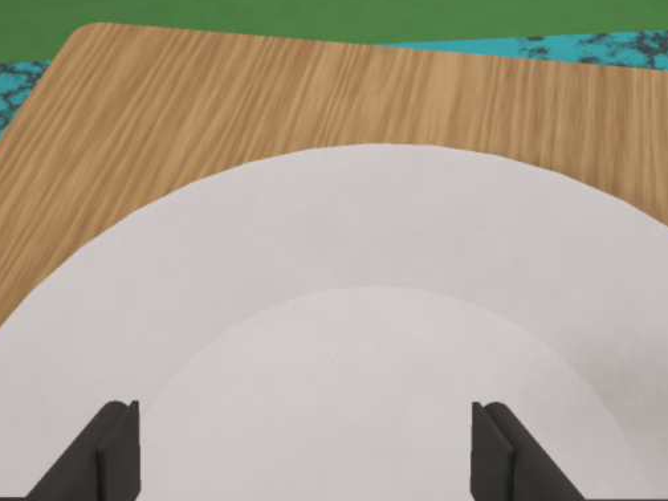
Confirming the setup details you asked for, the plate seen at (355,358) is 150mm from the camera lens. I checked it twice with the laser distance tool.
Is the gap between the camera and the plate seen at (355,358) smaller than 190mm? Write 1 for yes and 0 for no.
1
